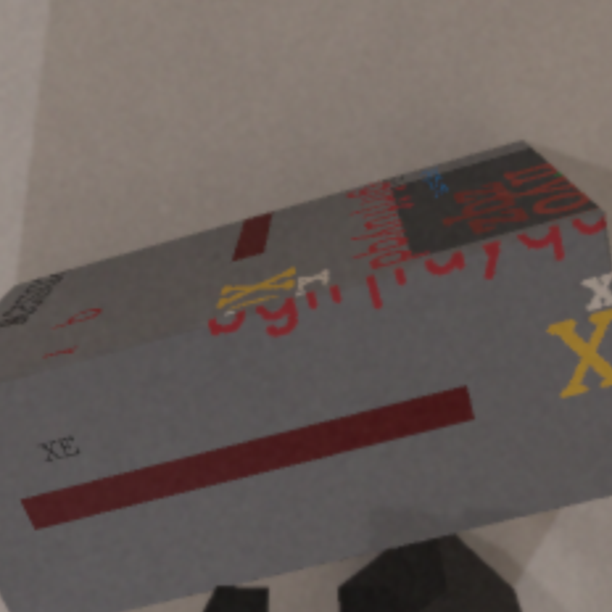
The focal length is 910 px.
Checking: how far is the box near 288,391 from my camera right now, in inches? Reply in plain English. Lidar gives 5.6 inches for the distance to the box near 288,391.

It's 5.6 inches, as stated.

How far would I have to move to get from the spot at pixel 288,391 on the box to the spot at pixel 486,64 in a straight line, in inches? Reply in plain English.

3.3 inches

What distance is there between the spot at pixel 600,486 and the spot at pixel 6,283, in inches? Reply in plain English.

It comes to 5.2 inches.

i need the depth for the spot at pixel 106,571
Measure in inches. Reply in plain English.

6.1 inches from the camera.

